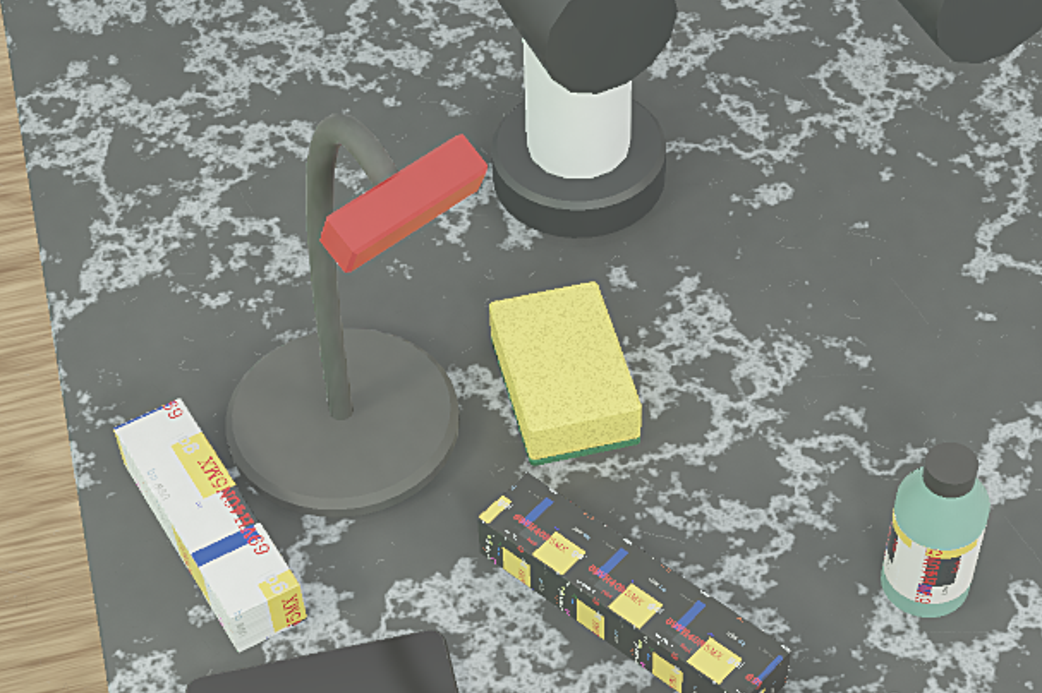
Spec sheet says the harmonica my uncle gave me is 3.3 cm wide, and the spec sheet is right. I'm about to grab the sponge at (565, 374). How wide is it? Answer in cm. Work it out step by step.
Depth: about 131.2 cm
Edges: (507, 391), (621, 355)
Size in pixels = sqrt((621 - 507)^2 + (391 - 355)^2) = 120 px
Focal length: about 2070 px
Actual size = depth * size in pixels / focal length = 131.2 * 120 / 2070 = 7.6 cm
